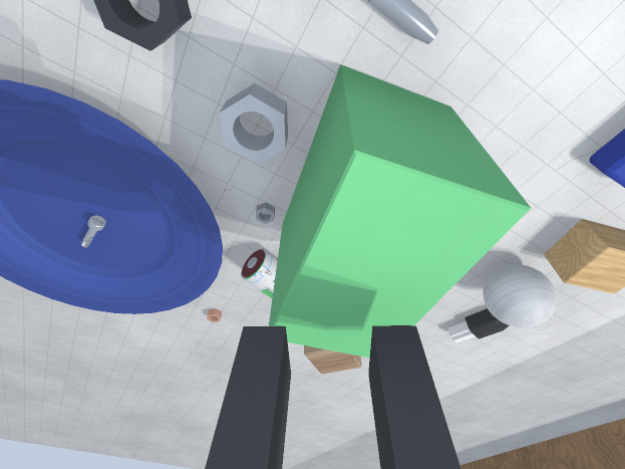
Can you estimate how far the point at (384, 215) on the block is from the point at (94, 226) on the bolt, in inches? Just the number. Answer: 6.2
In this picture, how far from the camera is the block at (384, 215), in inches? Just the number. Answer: 3.4
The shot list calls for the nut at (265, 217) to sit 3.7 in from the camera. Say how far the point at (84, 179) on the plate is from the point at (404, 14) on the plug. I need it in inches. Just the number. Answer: 6.3
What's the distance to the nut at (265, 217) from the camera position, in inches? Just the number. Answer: 7
